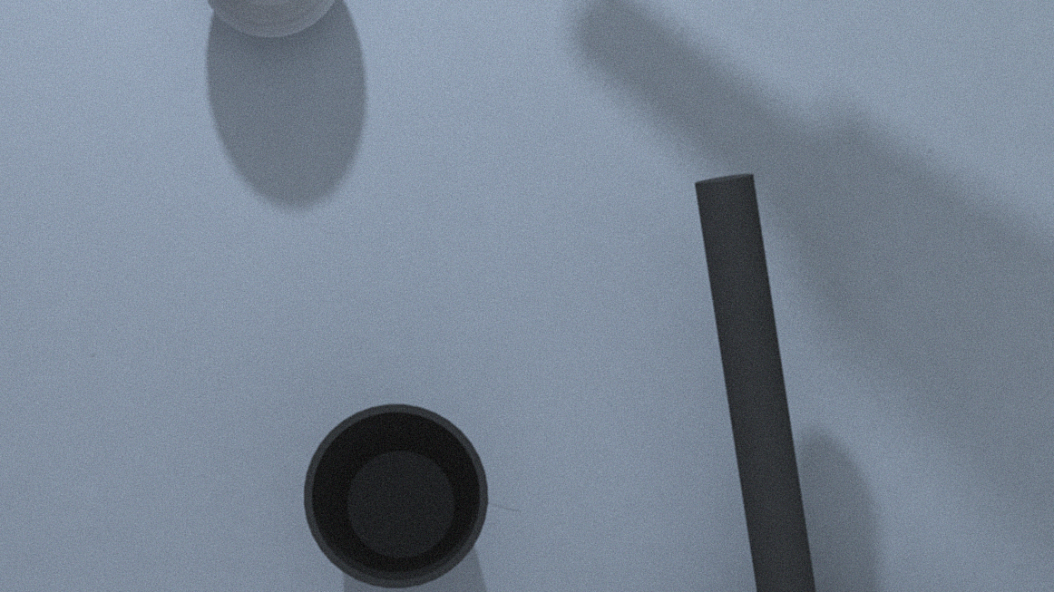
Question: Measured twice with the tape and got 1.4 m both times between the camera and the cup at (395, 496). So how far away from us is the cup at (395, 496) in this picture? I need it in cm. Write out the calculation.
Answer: Distance ≈ 140.0 cm (given)
No estimate is needed, so the answer is 140.0 cm.
